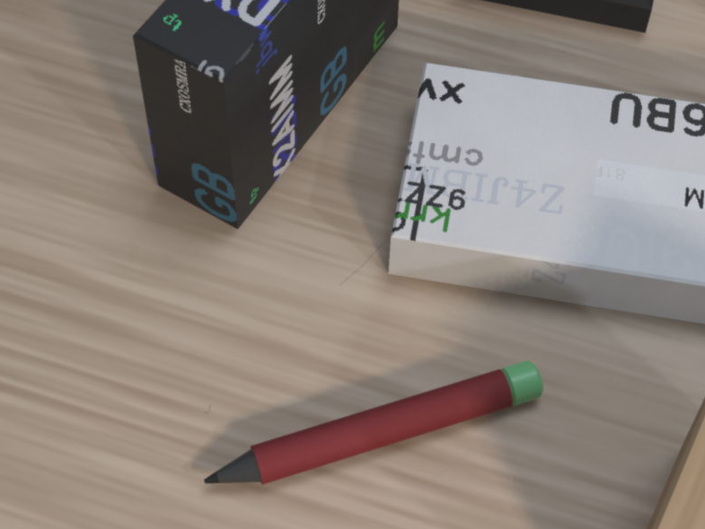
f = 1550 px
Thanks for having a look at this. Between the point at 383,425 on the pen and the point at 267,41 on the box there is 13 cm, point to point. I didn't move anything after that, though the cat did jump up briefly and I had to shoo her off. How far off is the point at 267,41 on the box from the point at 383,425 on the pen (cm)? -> 13 centimetres.
